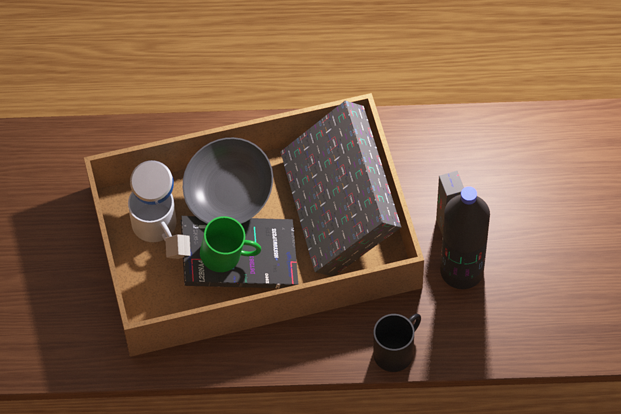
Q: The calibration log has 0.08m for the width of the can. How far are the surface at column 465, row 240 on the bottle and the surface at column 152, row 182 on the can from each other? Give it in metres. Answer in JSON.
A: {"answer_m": 0.62}
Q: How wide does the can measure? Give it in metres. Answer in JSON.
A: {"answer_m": 0.08}
